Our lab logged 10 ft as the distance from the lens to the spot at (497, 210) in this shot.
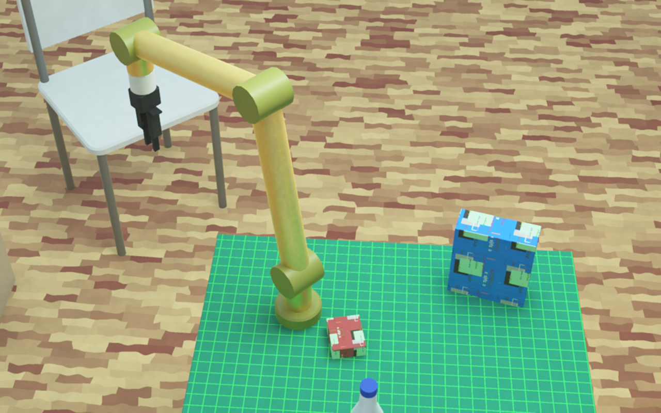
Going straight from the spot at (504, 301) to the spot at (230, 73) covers 2.3 ft.
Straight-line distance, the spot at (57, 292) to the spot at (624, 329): 5.2 ft.
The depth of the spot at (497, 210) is 10 ft.
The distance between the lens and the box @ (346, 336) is 6 ft.
